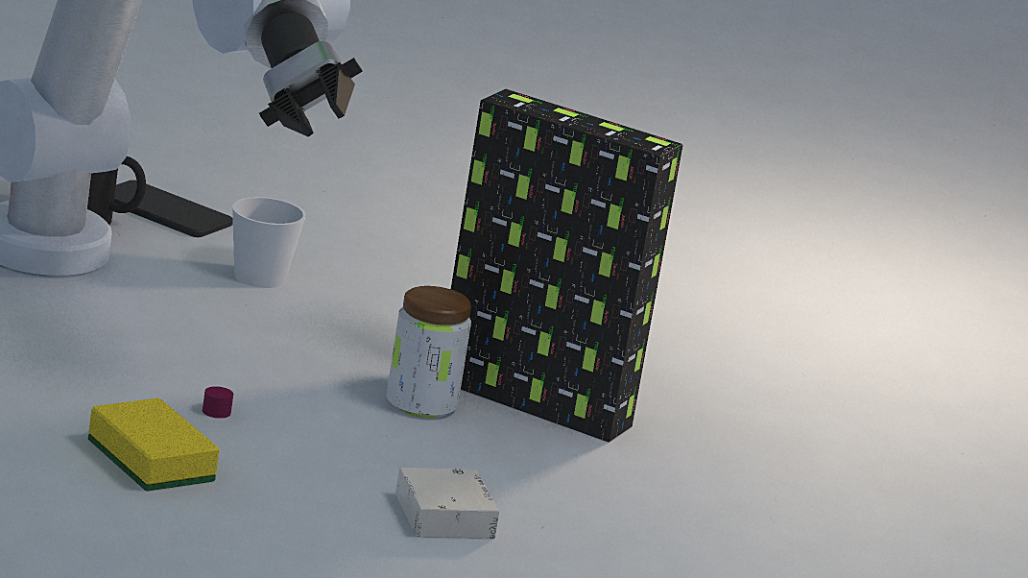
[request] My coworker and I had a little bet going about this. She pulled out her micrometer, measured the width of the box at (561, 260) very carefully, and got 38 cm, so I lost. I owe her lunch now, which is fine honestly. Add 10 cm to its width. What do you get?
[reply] 48 cm
